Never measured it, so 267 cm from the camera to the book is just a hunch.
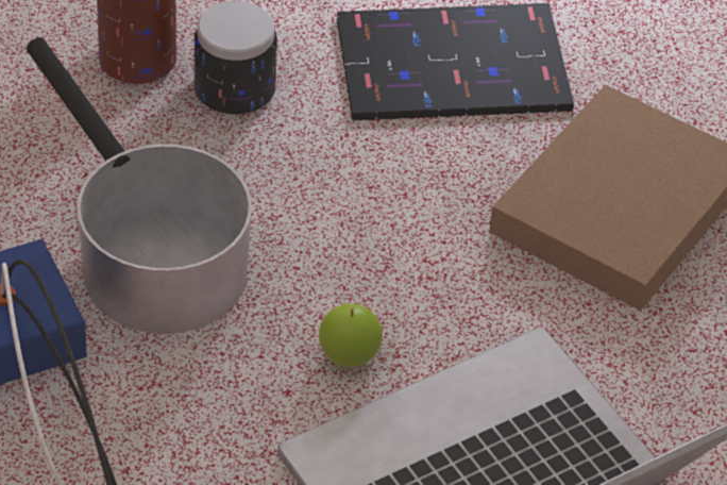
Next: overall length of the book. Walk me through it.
Depth ≈ 262.7 cm
Edge pixels: (343, 66), (561, 56)
Apparent size = √((561 - 343)² + (66 - 56)²) = 218 px
Focal length ≈ 2420 px
Physical size = depth × apparent size / focal length = 262.7 × 218 / 2420 = 23.7 cm
